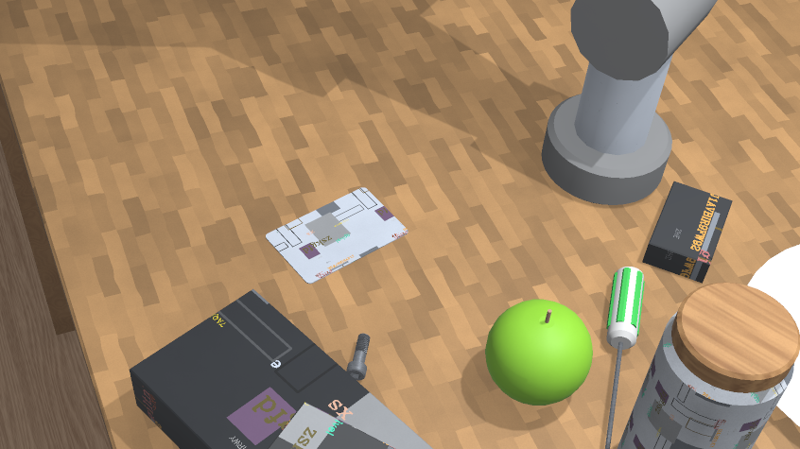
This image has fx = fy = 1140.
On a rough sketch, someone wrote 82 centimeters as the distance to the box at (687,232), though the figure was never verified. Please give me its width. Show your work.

Depth ~ 79.4 cm
Edge pixels: (658, 221), (717, 242)
Span in pixels = sqrt((717 - 658)**2 + (242 - 221)**2) = 63 px
Actual span = depth * span in pixels / focal length = 79.4 * 63 / 1140 = 4.4 cm
